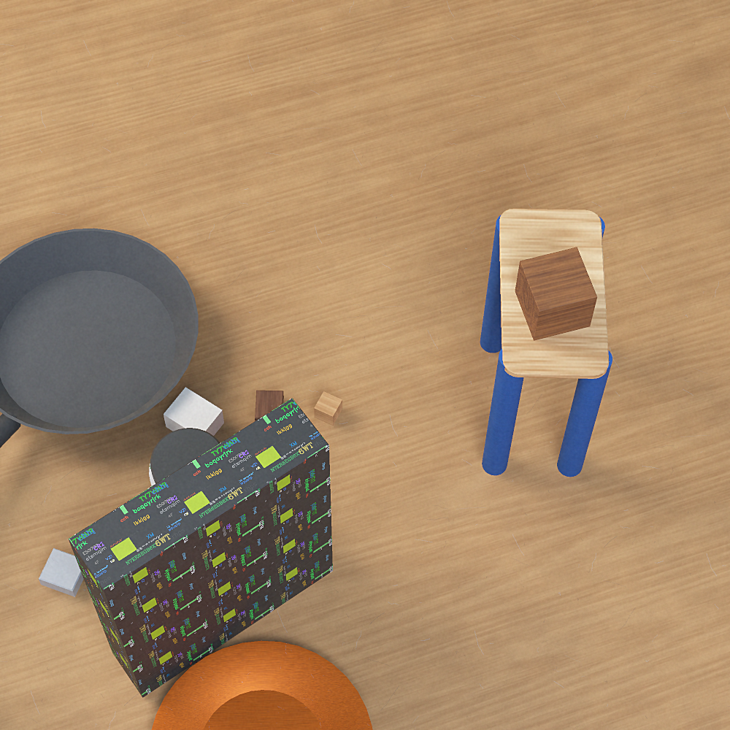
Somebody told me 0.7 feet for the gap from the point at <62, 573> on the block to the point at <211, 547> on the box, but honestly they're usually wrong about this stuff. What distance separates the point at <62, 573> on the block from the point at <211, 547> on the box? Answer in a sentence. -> A string stretched from the point at <62, 573> on the block to the point at <211, 547> on the box would measure 0.9 feet.
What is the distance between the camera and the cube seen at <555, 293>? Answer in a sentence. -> Along the camera's viewing axis, the cube seen at <555, 293> is 4.9 feet out.
